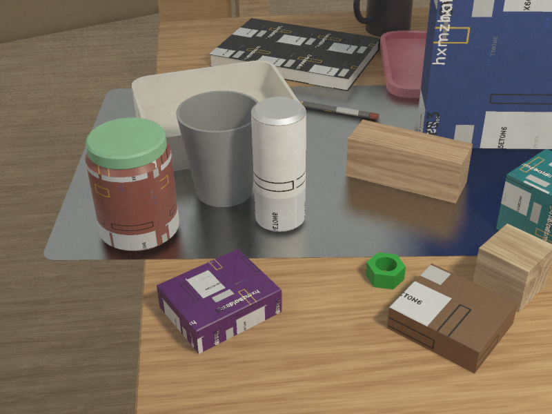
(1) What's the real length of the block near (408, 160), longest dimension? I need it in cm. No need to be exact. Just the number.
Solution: 13
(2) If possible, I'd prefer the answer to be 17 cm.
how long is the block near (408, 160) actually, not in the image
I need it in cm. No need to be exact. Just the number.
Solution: 13
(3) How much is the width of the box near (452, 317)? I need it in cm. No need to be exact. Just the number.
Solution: 9
